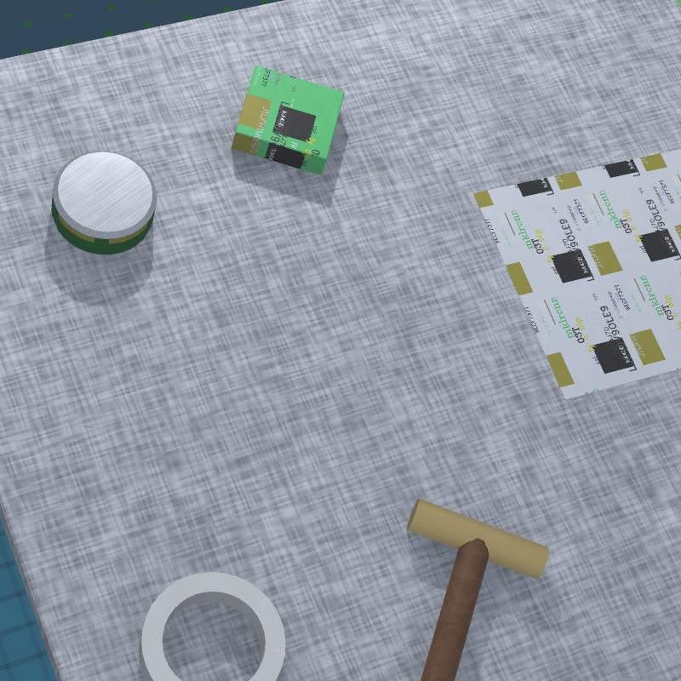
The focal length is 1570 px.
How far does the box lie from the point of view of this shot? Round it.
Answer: 137 centimetres
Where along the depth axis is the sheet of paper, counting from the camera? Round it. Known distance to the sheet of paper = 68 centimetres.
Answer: 68 centimetres
